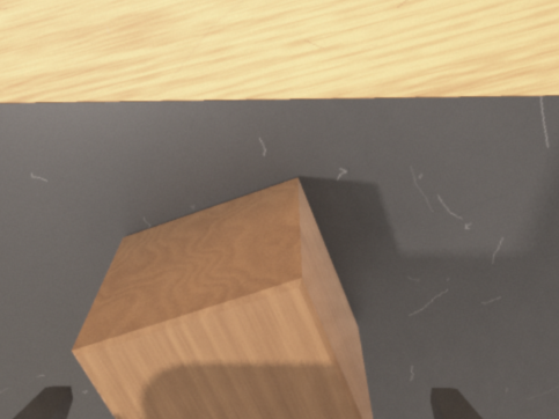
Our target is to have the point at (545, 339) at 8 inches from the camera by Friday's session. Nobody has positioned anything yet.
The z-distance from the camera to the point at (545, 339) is 9 inches.
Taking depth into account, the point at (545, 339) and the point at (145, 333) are 5 inches apart.
